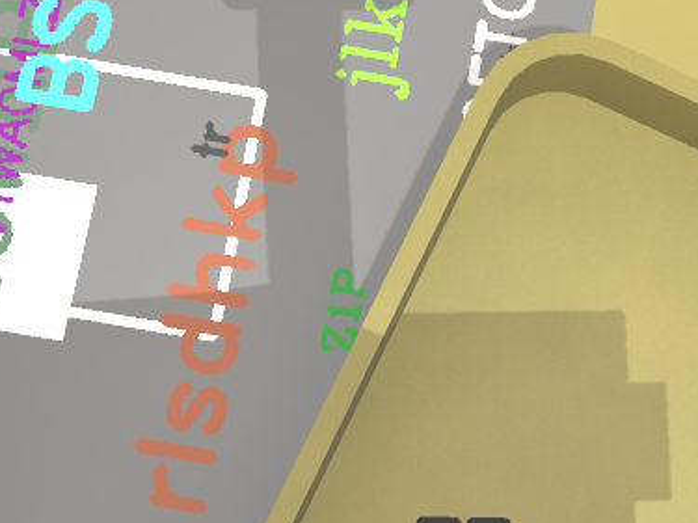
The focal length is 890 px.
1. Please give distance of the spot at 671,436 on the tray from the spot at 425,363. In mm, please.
approximately 57 millimeters
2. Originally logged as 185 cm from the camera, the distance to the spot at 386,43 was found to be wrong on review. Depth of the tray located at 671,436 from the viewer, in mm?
approximately 188 millimeters
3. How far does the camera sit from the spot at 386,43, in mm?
approximately 214 millimeters
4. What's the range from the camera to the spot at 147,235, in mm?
approximately 208 millimeters
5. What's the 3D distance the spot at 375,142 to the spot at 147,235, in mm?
approximately 56 millimeters
